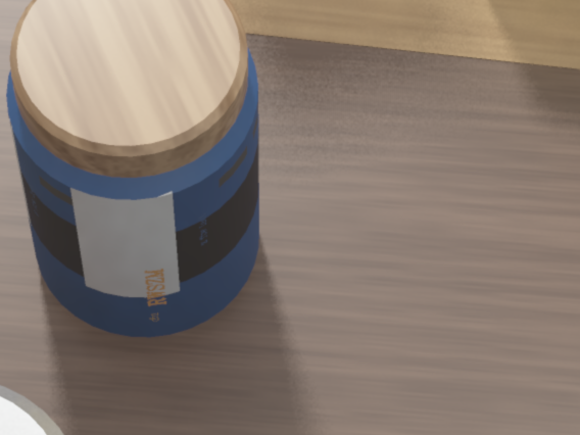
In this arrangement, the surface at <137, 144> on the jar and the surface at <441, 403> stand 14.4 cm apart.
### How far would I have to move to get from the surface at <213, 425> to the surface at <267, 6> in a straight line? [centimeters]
approx. 15 cm

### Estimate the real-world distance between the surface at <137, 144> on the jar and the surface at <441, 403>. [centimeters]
14.4 cm

